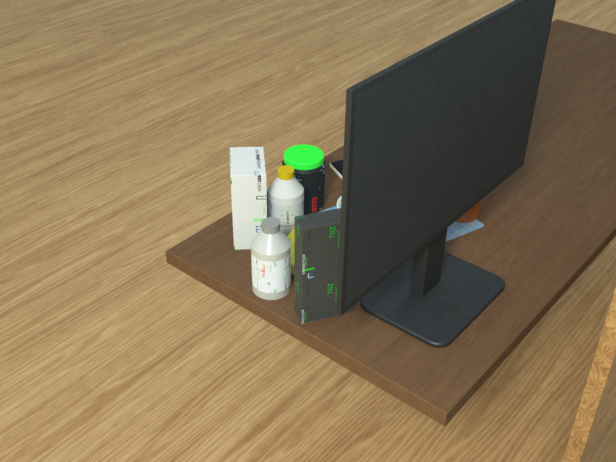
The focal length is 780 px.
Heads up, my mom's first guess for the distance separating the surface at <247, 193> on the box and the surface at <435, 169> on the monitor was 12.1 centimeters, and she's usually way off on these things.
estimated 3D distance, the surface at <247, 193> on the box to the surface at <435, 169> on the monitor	36.6 centimeters.
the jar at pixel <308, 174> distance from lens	145.3 centimeters.
